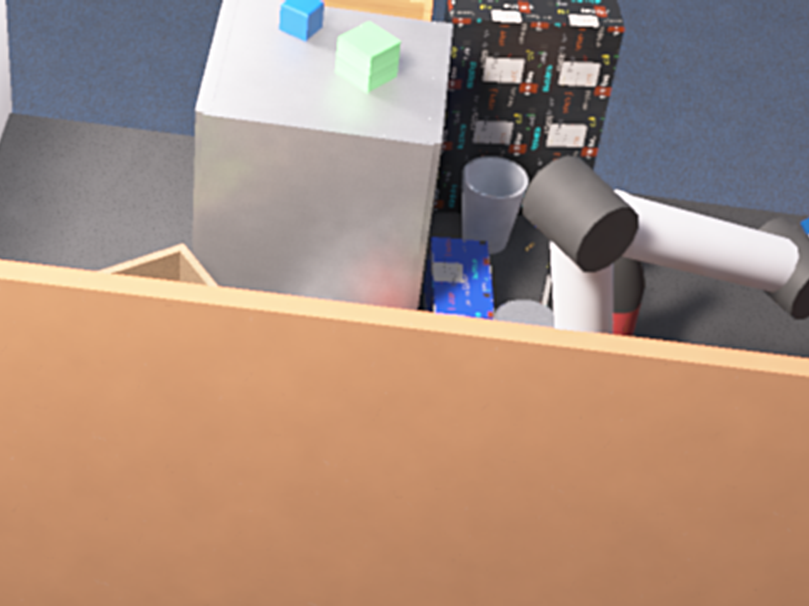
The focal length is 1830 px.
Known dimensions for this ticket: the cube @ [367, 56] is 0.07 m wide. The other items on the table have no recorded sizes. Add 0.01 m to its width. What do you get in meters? 0.08 m
